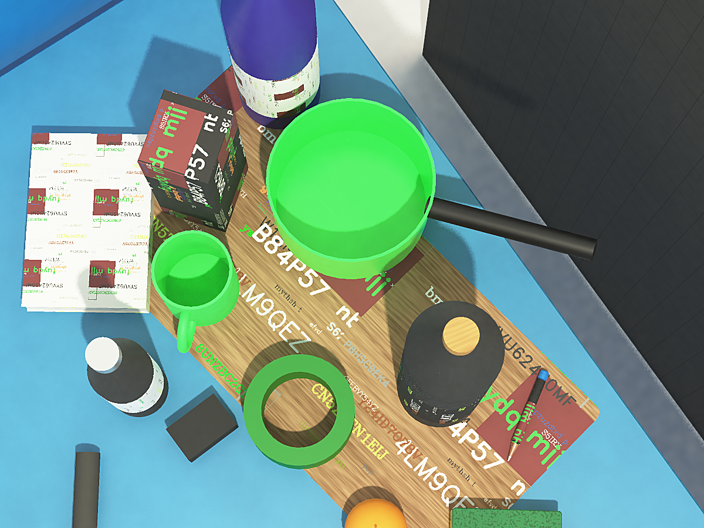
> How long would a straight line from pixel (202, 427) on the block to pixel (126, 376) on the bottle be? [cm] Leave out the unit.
16
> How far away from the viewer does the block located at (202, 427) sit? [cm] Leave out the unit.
147
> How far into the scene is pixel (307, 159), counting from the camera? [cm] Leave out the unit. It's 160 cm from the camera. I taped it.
160
